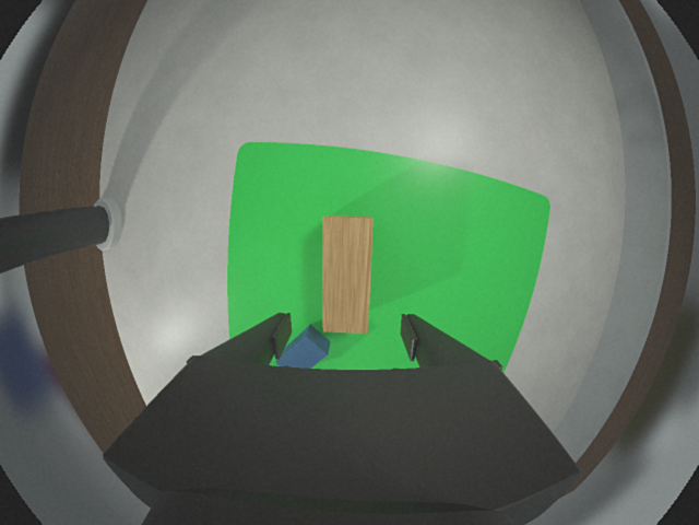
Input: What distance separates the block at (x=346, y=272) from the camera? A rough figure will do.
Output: about 24cm
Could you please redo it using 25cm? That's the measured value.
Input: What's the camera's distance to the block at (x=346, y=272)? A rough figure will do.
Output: 25cm
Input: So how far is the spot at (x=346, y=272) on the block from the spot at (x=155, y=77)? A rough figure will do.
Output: about 47cm
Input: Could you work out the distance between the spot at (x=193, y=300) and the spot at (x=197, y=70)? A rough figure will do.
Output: about 36cm
